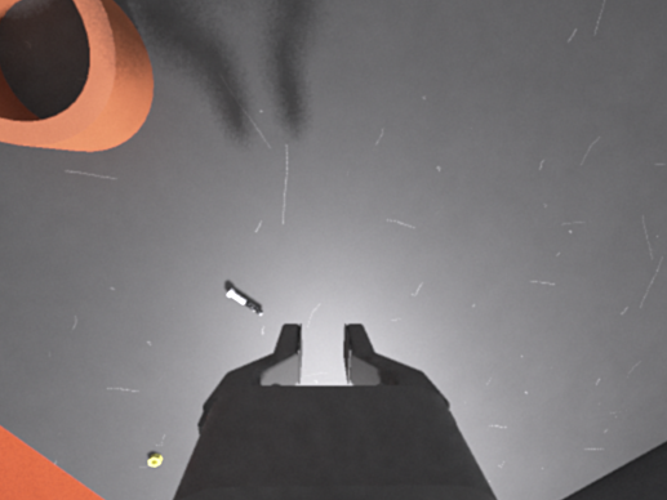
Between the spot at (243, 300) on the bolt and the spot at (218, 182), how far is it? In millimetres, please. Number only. 96
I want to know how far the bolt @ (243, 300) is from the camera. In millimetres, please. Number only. 233
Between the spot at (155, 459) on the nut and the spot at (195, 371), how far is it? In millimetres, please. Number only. 102
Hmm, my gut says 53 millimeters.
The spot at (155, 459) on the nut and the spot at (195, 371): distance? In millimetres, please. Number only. 102
